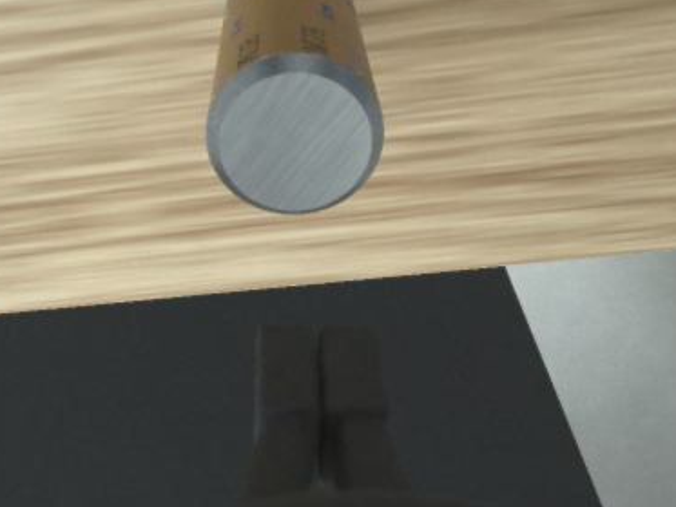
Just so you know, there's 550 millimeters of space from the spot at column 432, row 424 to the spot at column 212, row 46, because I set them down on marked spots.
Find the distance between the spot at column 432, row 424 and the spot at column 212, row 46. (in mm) 550 mm.
